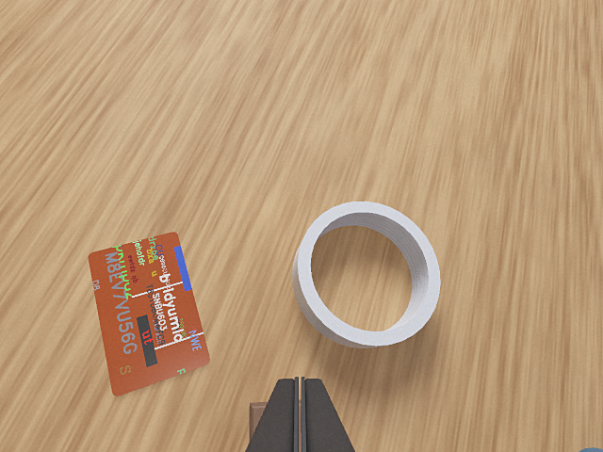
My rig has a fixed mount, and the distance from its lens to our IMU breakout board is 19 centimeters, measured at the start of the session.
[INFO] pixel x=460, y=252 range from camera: 27.5 centimeters
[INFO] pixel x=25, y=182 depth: 24.2 centimeters
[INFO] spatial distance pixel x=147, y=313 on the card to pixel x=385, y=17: 32.8 centimeters
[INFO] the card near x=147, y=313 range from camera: 22.4 centimeters
